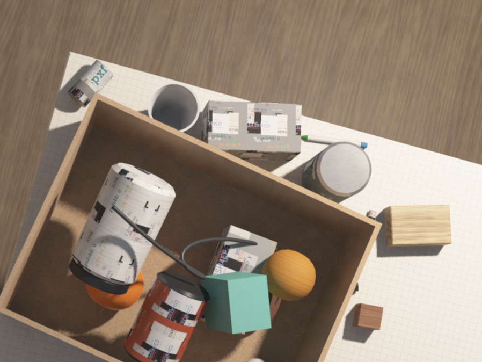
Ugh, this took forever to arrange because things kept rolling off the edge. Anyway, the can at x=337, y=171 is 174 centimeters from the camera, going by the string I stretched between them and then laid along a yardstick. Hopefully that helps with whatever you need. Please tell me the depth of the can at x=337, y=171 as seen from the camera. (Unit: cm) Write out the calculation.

Depth ≈ 174.0 cm (as stated)
There's nothing to calculate: the depth is 174.0 cm.
